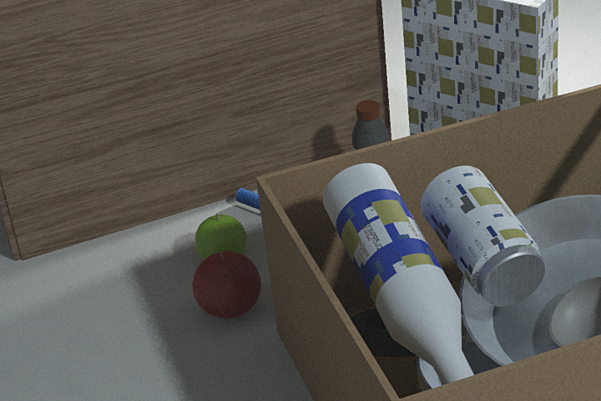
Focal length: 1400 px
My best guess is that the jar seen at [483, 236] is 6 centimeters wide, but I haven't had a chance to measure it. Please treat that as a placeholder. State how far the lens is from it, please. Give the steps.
True span ~ 7.6 cm
Edge pixels: (452, 258), (513, 213)
Span in the image = sqrt((513 - 452)**2 + (258 - 213)**2) = 76 px
Distance = focal length * true span / span in the image = 1400 * 7.6 / 76 = 140.0 cm
